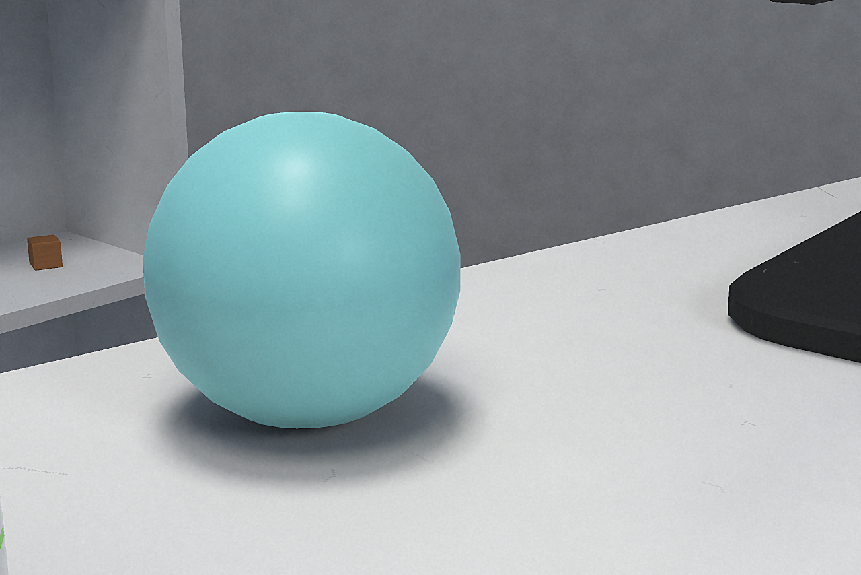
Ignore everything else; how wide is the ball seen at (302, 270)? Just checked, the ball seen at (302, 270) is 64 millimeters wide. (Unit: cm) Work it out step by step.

Physical span = 6.4 cm (given)
Answer: 6.4 cm
